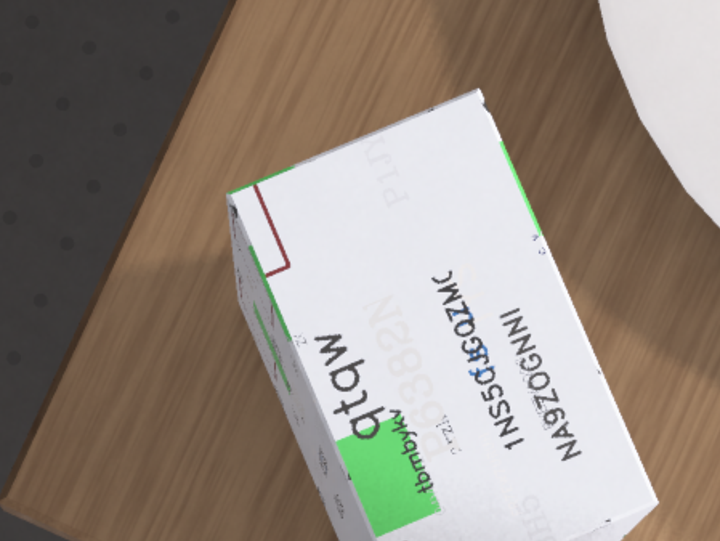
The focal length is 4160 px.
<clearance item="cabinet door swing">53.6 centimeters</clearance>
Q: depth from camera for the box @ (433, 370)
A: About 83.6 centimeters
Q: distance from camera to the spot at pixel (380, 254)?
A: About 84 centimeters
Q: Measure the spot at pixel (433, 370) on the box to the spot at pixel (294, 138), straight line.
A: About 18.6 centimeters
